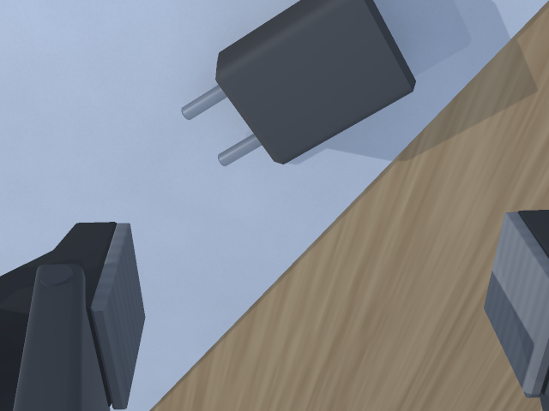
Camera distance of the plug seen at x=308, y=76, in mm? 171 millimetres.
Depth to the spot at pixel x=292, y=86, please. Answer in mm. 173 millimetres.
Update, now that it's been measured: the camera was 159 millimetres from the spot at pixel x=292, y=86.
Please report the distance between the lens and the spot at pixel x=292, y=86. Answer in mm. 159 millimetres.
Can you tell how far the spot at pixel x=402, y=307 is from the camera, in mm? 227 millimetres.
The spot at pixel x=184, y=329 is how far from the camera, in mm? 227 millimetres.
